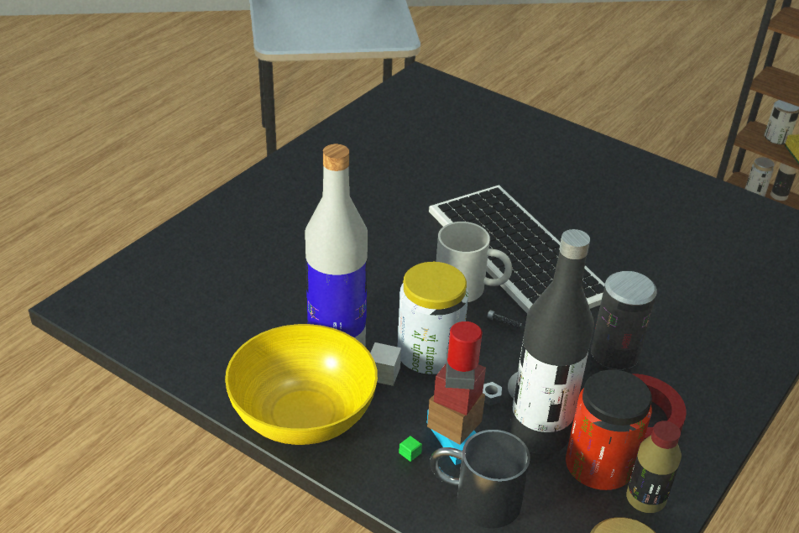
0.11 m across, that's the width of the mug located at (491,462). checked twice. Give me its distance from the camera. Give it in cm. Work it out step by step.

Physical size ≈ 11.0 cm (given)
Opposite edges: (457, 493), (529, 463)
Apparent size = √((529 - 457)² + (493 - 463)²) = 78 px
Focal length ≈ 1050 px
Depth = focal length · physical size / apparent size = 1050 · 11.0 / 78 = 148.1 cm
